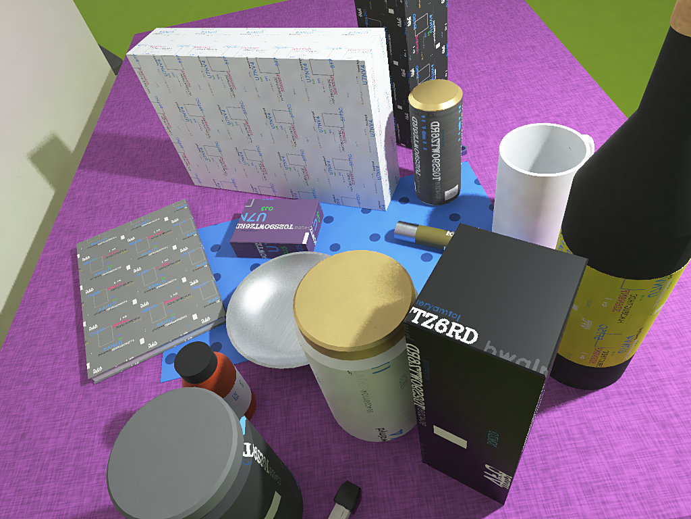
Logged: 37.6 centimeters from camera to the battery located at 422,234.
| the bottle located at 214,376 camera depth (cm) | 27.6 |
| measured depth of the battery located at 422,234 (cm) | 37.6 |
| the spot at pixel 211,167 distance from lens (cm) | 45.6 |
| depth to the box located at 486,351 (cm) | 15.4 |
